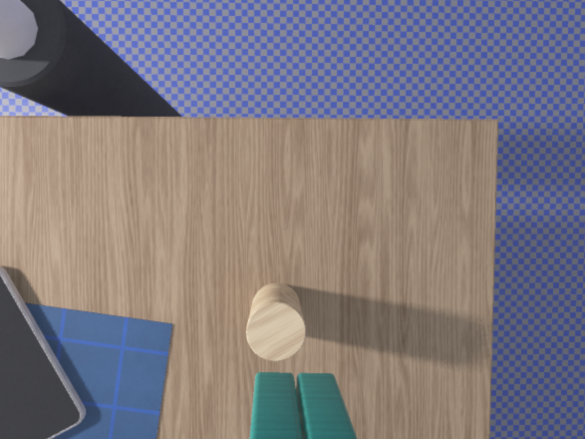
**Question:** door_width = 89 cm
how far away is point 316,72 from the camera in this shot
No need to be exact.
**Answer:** About 109 cm.

